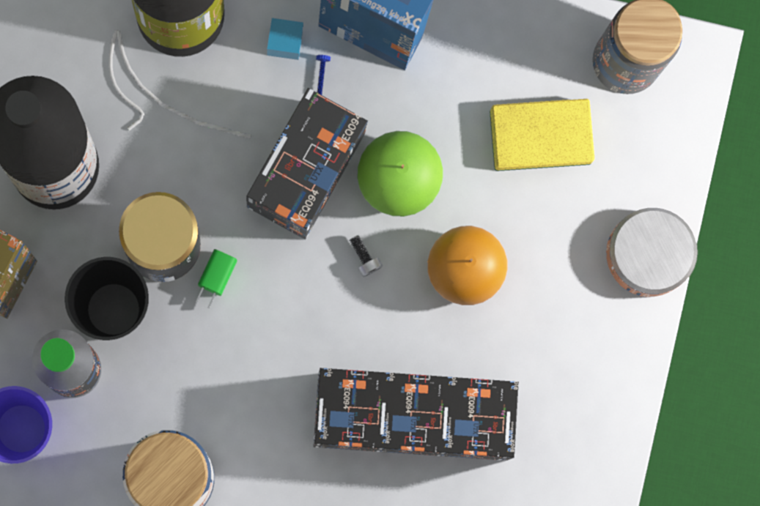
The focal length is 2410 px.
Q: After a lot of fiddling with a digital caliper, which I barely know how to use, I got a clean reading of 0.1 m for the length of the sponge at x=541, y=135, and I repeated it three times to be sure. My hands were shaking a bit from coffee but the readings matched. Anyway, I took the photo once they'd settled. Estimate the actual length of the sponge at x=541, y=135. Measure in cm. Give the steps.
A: Actual span ~ 10.0 cm, as given
So the length is 10.0 cm.
